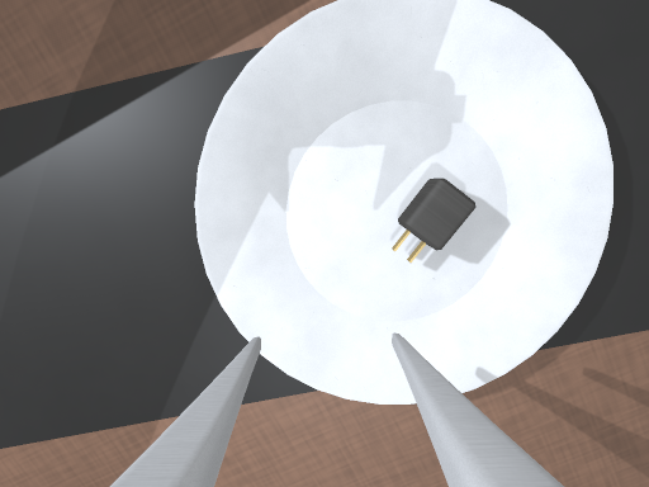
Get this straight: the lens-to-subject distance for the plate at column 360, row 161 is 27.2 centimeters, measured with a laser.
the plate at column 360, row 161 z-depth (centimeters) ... 27.2
